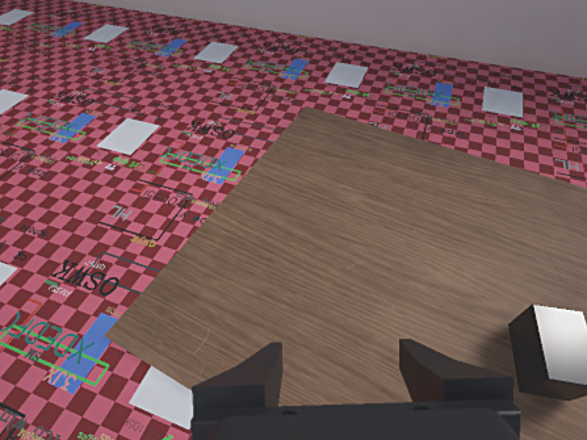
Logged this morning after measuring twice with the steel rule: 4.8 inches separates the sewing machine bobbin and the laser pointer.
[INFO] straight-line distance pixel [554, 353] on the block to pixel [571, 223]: 6.8 inches.
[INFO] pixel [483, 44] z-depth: 21.3 inches.
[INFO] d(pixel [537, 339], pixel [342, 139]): 11.4 inches.
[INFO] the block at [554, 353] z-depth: 8.3 inches.
